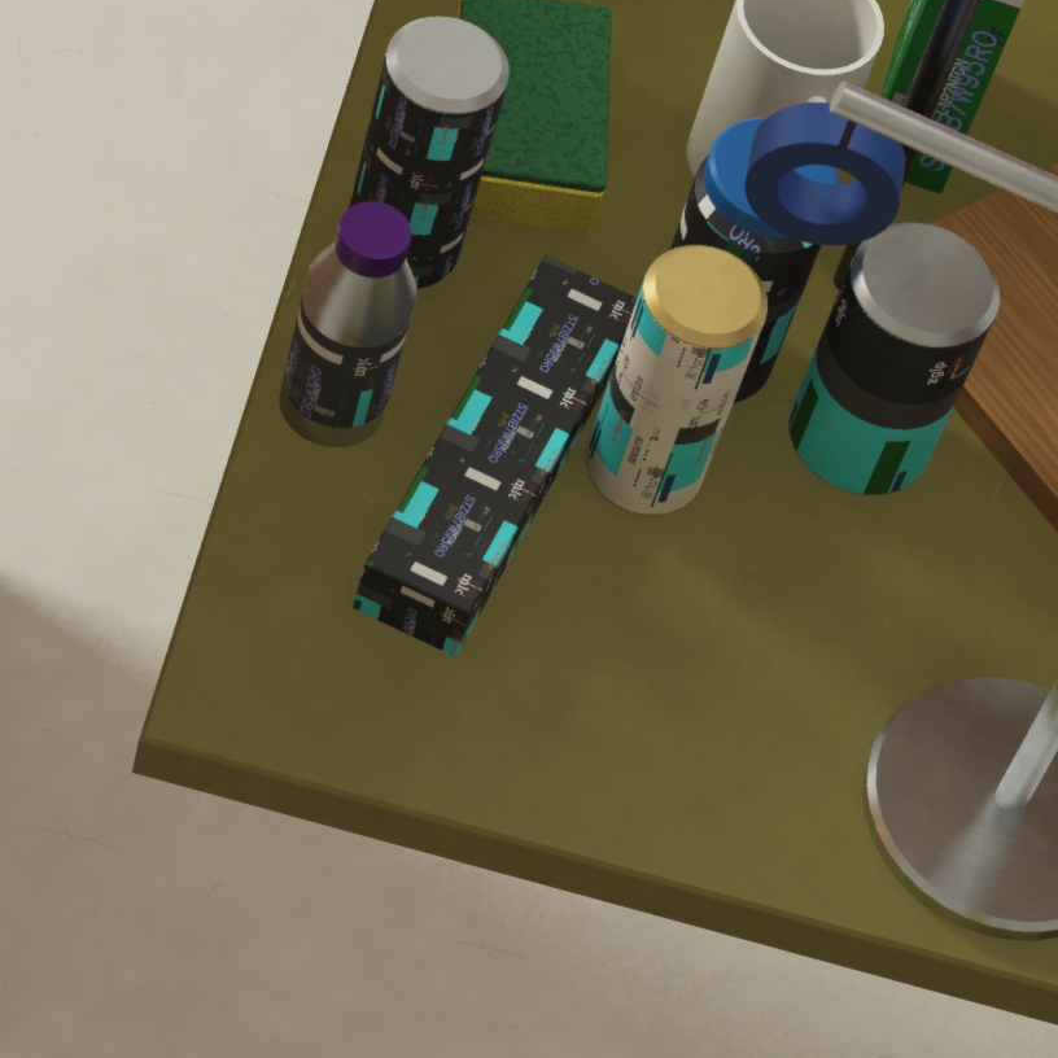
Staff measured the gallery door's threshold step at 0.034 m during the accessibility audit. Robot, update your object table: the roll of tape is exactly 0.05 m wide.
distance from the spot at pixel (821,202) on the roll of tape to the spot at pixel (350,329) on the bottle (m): 0.29
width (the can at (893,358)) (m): 0.06
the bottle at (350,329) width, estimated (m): 0.04
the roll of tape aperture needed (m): 0.05
